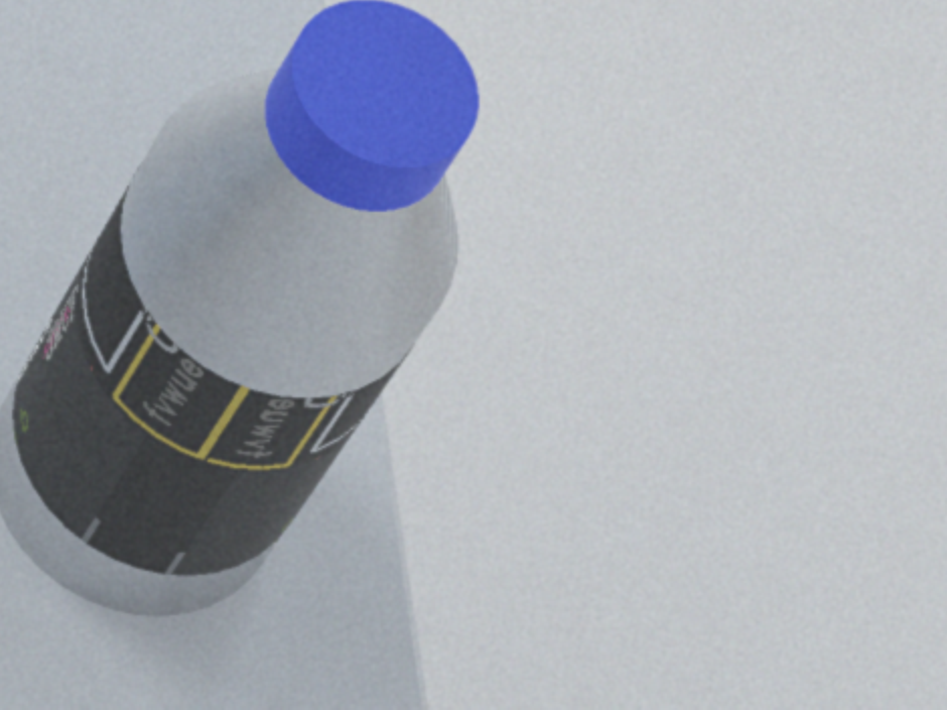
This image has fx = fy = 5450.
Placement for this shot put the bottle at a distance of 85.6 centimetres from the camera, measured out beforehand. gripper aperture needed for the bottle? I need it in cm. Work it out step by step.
Distance = 85.6 cm, as given
Edge pixels: (108, 220), (385, 386)
Apparent size = √((385 - 108)² + (386 - 220)²) = 323 px
True size = distance × apparent size / focal length = 85.6 × 323 / 5450 = 5.1 cm
